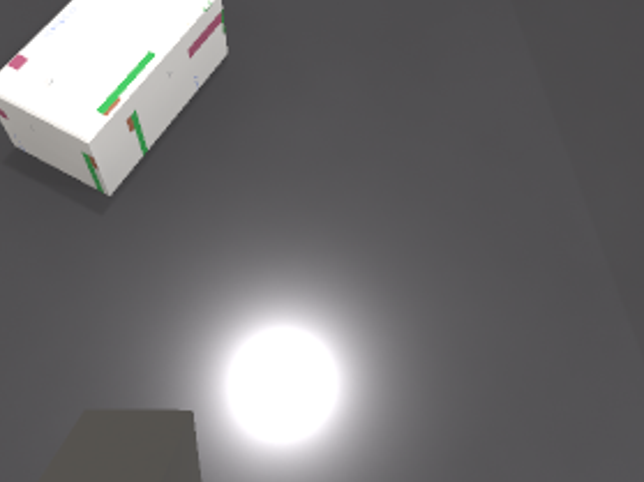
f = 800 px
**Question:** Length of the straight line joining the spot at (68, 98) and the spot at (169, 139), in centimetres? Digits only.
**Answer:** 4

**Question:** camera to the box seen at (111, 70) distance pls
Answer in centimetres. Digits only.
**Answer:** 23.7

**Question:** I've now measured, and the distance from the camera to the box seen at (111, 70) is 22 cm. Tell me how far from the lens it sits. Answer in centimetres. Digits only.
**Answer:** 22

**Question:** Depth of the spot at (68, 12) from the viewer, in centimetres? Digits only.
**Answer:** 22.8

